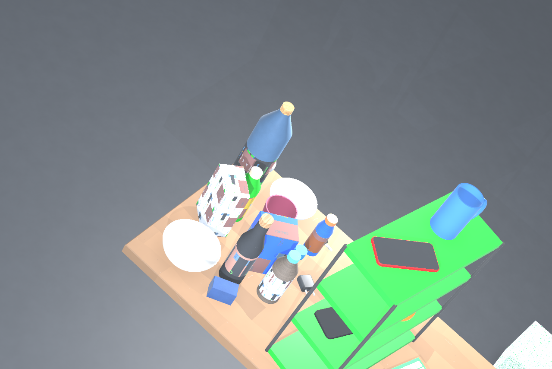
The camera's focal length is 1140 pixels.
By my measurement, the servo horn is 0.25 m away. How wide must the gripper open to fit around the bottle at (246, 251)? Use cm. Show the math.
Depth: about 261.0 cm
Opposite edges: (237, 241), (259, 255)
Size in the image = sqrt((259 - 237)^2 + (255 - 241)^2) = 26 px
True size = depth * size in the image / focal length = 261.0 * 26 / 1140 = 6.0 cm
